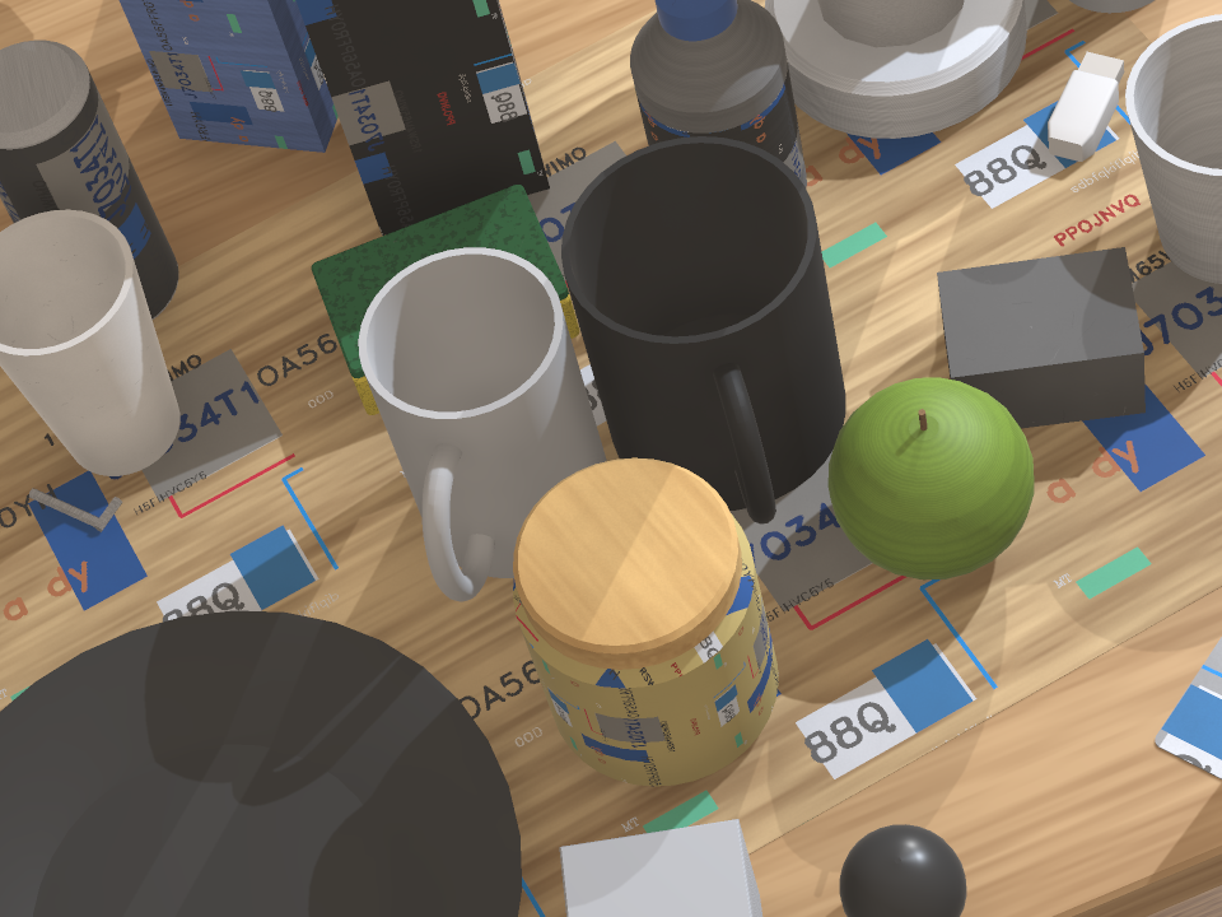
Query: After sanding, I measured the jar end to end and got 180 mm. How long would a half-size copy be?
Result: 90 mm
